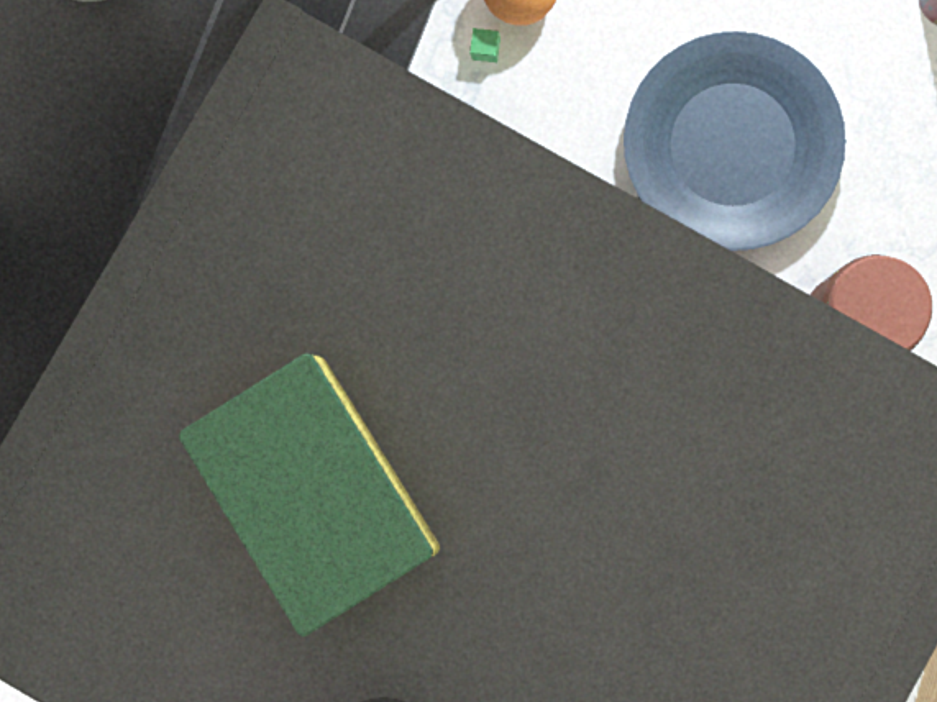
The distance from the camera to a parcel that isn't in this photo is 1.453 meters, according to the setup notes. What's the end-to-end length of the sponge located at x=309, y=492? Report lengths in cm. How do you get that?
Distance from the camera ≈ 54.9 cm
Edges: (246, 391), (372, 595)
Span in pixels = √((372 - 246)² + (595 - 391)²) = 240 px
Focal length ≈ 1350 px
True span = distance from the camera · span in pixels / focal length = 54.9 · 240 / 1350 = 9.8 cm
